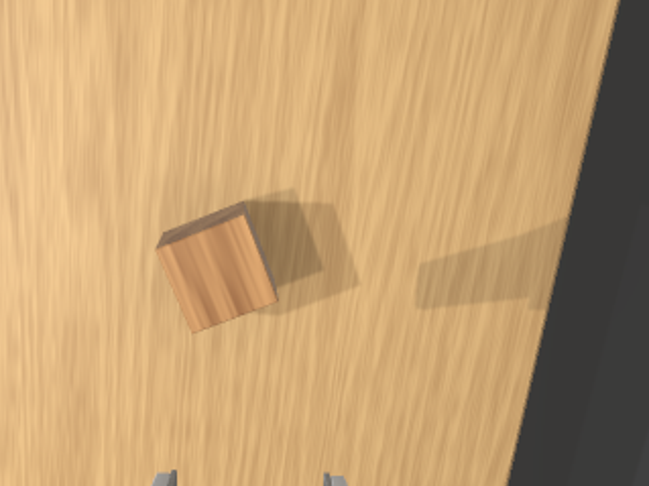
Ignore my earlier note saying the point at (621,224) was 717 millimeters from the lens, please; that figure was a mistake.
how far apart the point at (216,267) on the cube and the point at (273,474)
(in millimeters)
approx. 111 mm
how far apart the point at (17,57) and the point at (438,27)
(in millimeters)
approx. 155 mm
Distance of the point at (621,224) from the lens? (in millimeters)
approx. 525 mm
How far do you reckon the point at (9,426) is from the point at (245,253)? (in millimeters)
approx. 136 mm
